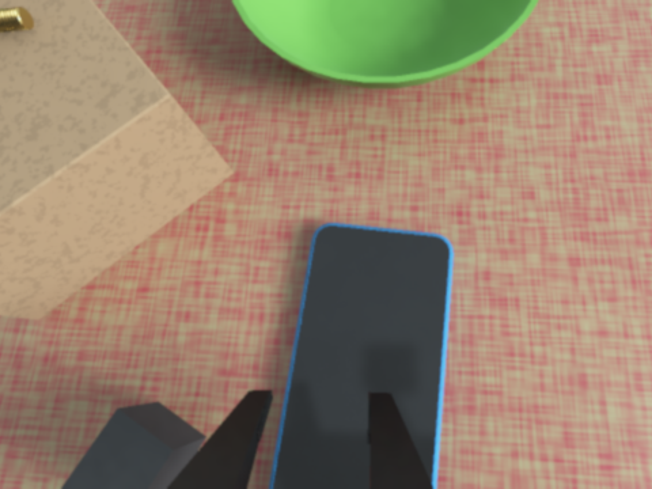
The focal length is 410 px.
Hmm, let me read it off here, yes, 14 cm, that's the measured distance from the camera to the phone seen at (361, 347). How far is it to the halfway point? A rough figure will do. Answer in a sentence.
That would be 7 cm.
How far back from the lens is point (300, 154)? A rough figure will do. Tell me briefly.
17 cm from the camera.
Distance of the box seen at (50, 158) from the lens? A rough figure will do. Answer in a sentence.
That's 12 cm.
